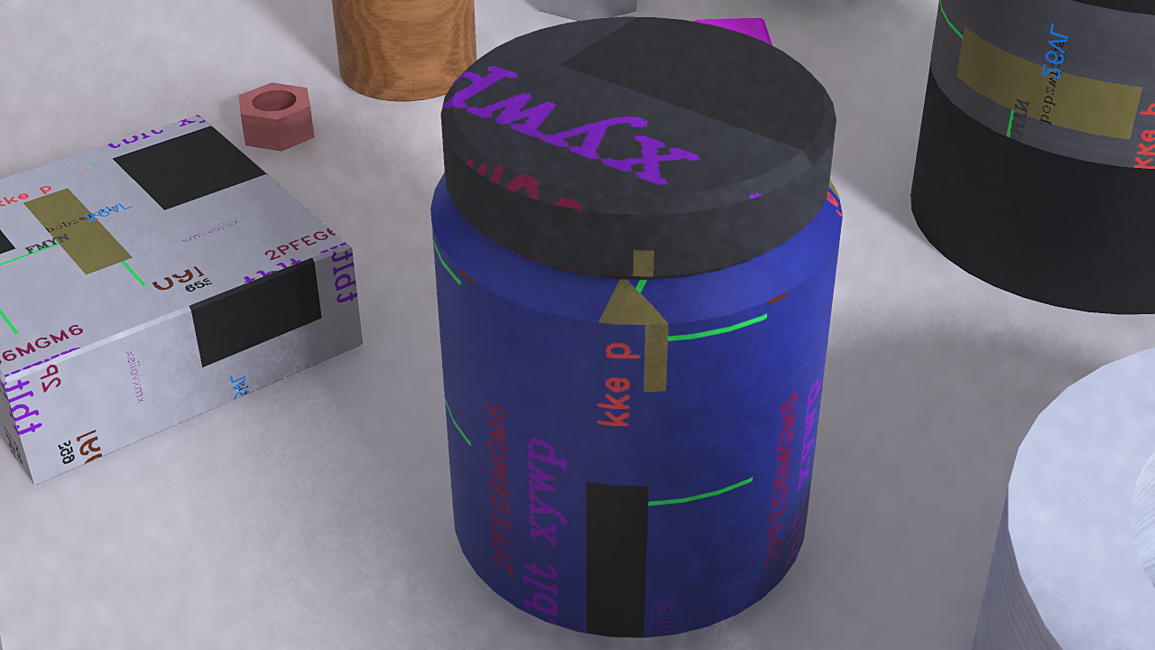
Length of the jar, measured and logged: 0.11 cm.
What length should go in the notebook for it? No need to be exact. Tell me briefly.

That 0.11 cm doesn't fit this picture. I'd estimate 0.11 metres.

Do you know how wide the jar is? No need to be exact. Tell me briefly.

0.07 metres, roughly.

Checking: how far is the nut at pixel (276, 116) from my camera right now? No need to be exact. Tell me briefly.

Close to 0.42 metres.

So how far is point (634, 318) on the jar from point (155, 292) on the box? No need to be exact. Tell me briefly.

roughly 0.13 metres

